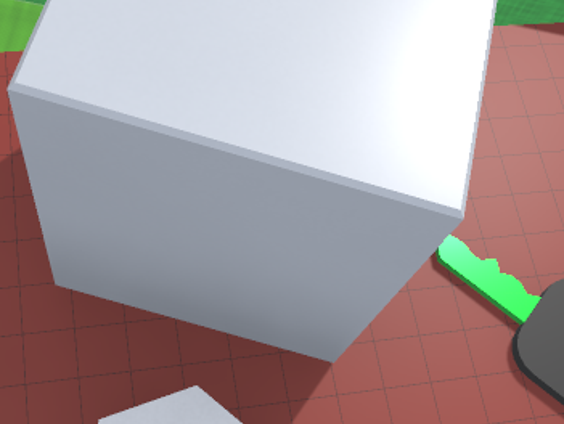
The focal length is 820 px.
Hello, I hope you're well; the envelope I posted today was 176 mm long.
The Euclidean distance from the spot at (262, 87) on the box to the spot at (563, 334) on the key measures 106 mm.
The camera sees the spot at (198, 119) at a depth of 105 mm.
